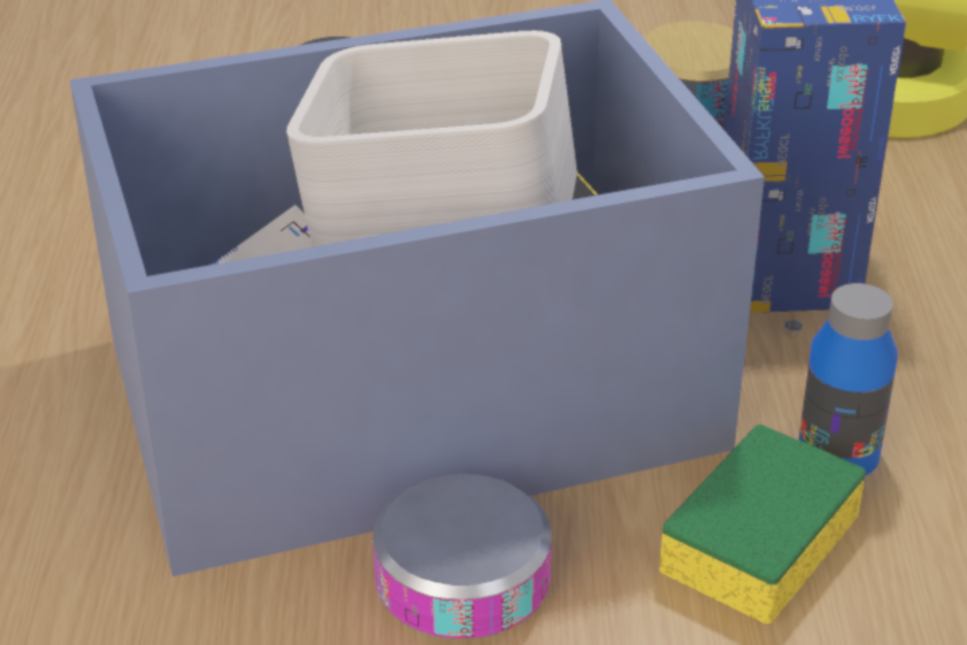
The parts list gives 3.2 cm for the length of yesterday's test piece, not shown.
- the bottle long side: 9.1 cm
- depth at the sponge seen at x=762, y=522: 82 cm
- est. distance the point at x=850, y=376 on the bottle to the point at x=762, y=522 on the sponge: 9 cm
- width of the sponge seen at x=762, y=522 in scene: 6.7 cm
